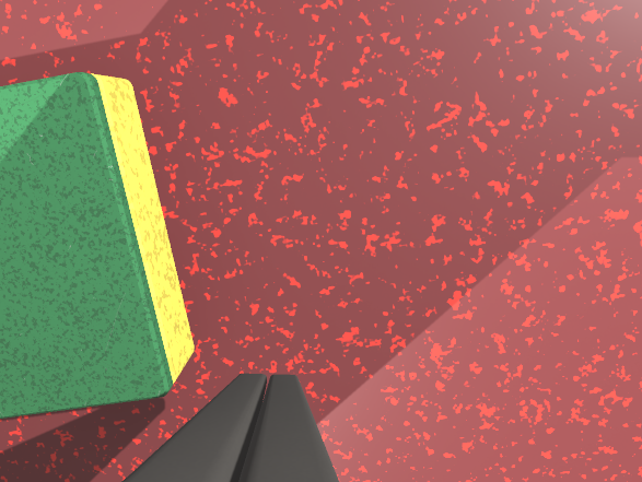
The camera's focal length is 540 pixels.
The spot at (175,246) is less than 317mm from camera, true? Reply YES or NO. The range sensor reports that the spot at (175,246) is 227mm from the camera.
YES
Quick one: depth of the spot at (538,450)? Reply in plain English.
The depth is 242mm.
